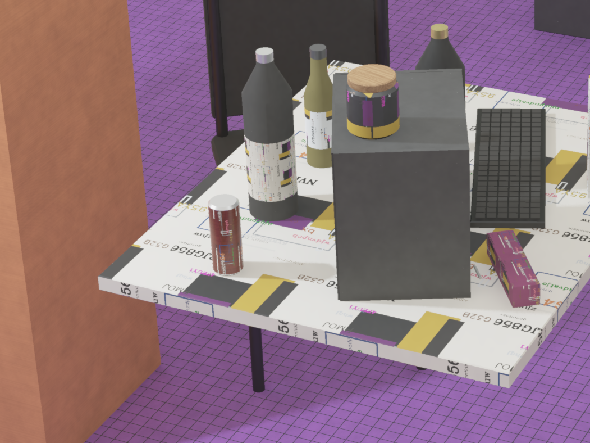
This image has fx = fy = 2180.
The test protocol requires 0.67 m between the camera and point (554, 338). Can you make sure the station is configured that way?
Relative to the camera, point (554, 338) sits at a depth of 5.08 m.
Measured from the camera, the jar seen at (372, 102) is 3.46 m away.
